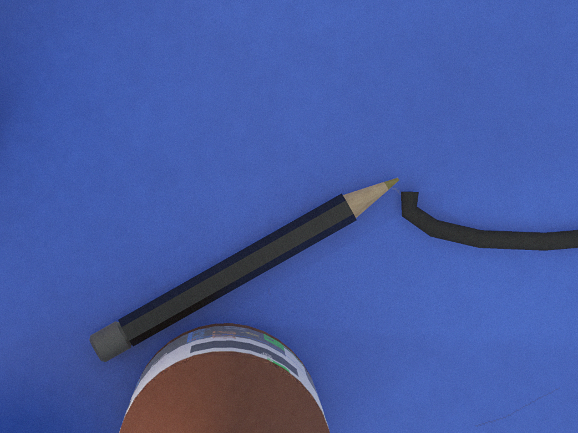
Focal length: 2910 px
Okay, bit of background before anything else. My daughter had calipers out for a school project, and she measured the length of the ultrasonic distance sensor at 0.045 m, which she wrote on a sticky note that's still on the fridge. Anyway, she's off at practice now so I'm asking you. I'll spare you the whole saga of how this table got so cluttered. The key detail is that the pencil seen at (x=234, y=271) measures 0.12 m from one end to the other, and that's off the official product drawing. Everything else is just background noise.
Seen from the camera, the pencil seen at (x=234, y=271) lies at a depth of 0.998 m.
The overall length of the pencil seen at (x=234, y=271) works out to 0.12 m.
